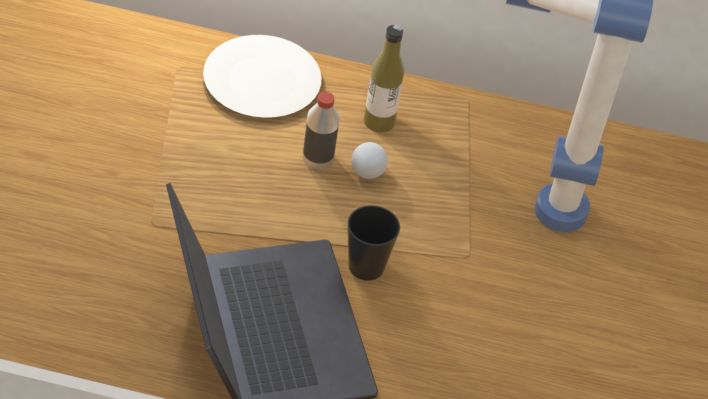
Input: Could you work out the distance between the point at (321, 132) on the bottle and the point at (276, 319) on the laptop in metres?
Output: approx 0.38 metres
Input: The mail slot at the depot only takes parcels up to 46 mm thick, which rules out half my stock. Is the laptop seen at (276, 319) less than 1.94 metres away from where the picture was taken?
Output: Nope.
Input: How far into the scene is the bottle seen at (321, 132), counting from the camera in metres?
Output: That's 2.88 metres.
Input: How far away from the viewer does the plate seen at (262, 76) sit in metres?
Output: The plate seen at (262, 76) sits about 3.09 metres away.
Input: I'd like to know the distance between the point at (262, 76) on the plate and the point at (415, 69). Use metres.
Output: I get 0.47 metres.
